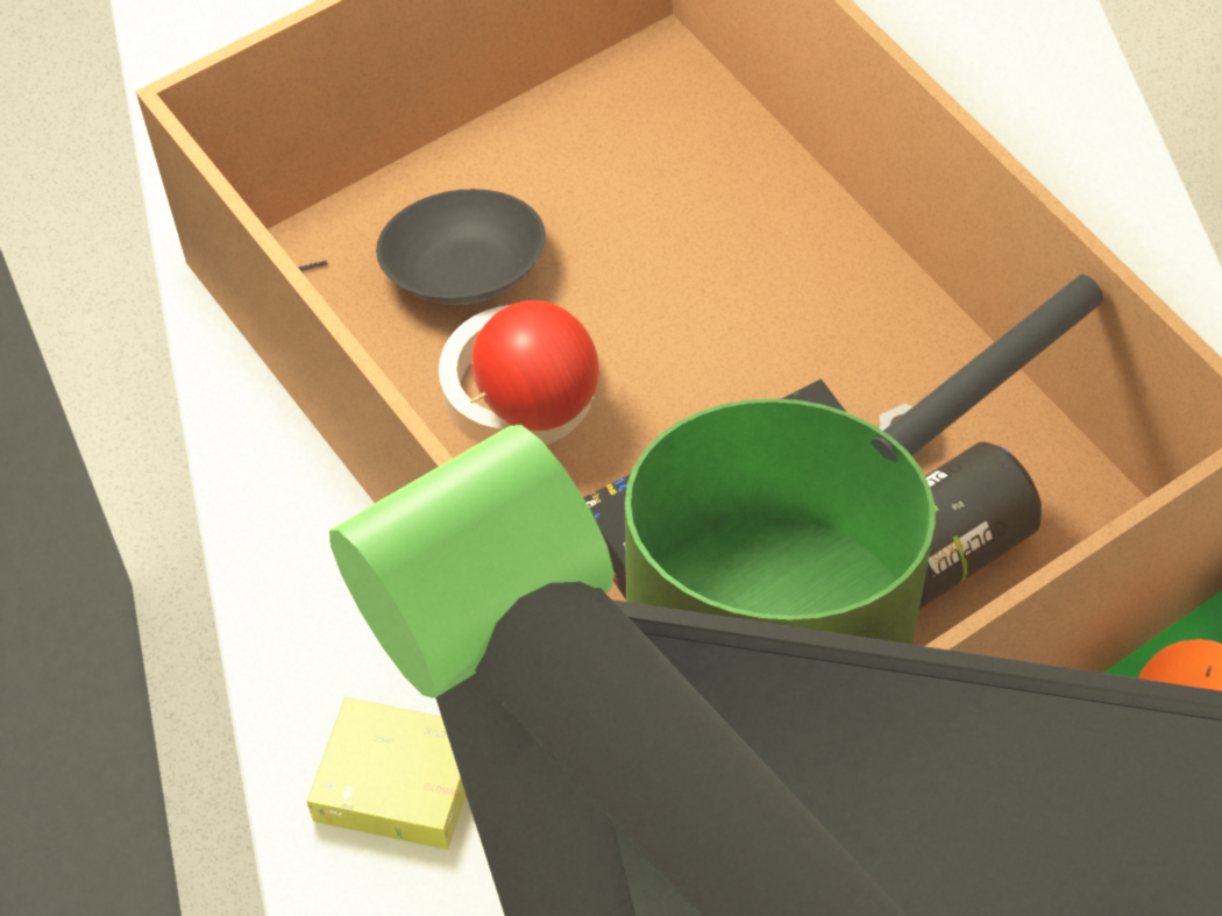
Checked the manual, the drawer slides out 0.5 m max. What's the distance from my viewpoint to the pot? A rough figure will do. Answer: 1.5 m
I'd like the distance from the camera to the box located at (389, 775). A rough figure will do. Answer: 1.5 m
